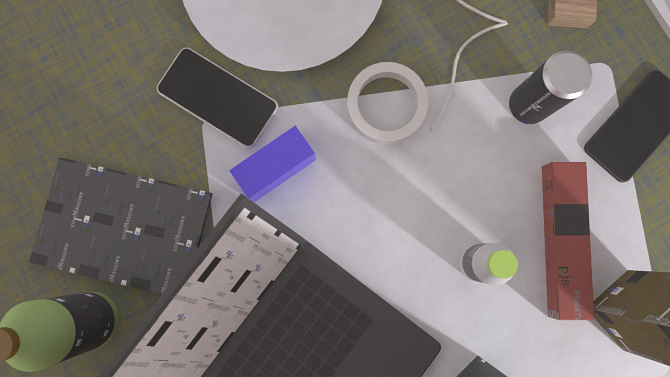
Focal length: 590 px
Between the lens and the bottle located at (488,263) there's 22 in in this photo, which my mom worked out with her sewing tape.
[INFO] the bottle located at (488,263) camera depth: 22 in
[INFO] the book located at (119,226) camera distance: 26 in
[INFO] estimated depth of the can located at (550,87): 22 in
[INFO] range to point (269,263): 24 in
